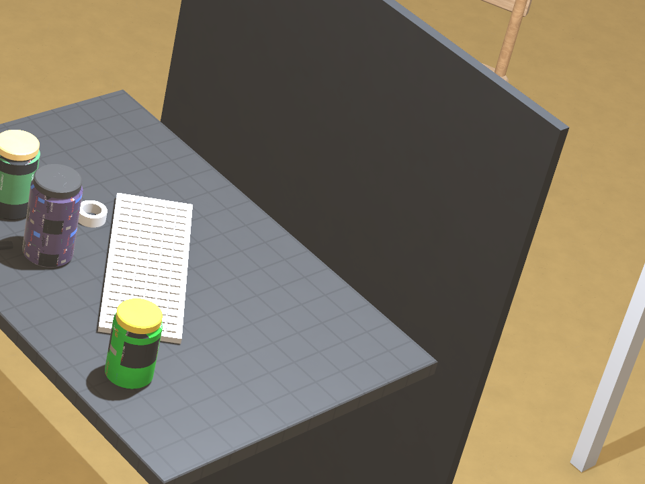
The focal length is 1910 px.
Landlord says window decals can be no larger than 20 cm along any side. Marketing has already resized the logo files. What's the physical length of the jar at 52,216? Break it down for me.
Depth: about 303.2 cm
Edge pixels: (45, 266), (59, 165)
Apparent size = sqrt((59 - 45)^2 + (266 - 165)^2) = 102 px
Real size = depth * apparent size / focal length = 303.2 * 102 / 1910 = 16.2 cm
